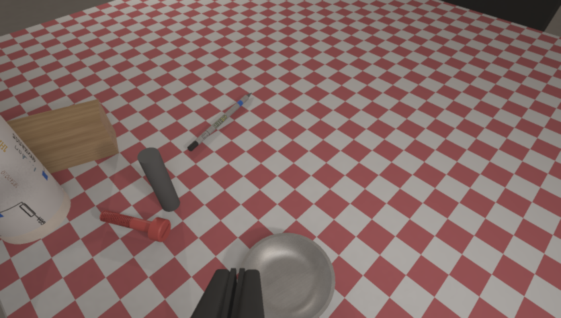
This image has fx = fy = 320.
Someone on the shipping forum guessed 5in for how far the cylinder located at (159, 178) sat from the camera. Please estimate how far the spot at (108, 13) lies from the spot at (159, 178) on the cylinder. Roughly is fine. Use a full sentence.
The distance from the spot at (159, 178) on the cylinder to the spot at (108, 13) is 22in.
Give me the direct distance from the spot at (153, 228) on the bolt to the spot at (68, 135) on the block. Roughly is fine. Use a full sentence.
The direct distance between the spot at (153, 228) on the bolt and the spot at (68, 135) on the block works out to 6in.
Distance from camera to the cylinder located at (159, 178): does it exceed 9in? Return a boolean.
True
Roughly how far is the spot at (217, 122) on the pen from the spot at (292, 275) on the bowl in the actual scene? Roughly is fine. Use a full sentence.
From the spot at (217, 122) on the pen to the spot at (292, 275) on the bowl it is 9in.
